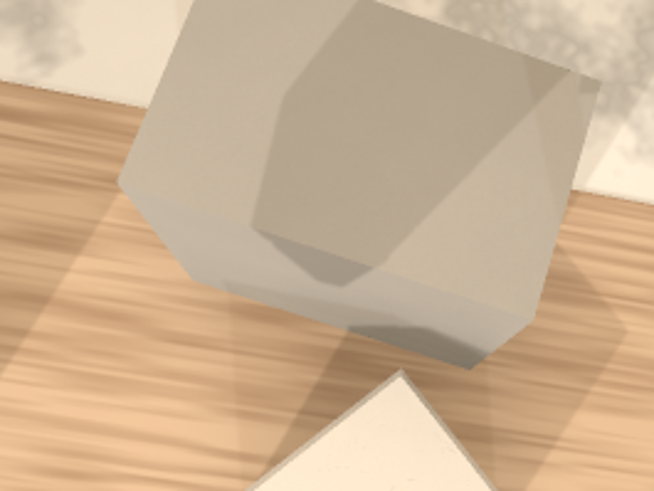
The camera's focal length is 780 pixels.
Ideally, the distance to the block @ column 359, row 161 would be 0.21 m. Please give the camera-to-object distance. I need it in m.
0.16 m

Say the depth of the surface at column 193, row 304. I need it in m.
0.24 m

